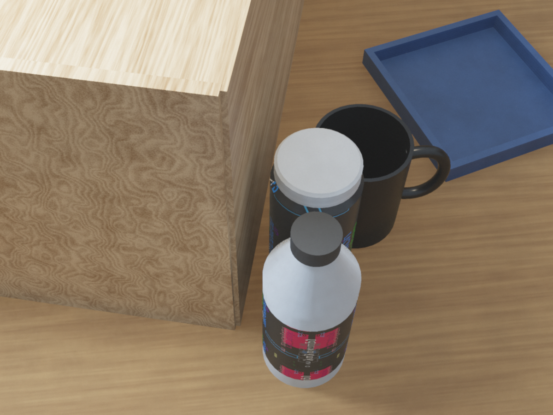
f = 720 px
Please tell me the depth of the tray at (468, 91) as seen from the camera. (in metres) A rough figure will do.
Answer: 0.7
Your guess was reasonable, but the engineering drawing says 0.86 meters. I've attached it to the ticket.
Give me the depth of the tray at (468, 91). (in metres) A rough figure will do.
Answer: 0.86
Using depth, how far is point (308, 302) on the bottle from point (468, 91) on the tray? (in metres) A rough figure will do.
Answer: 0.44
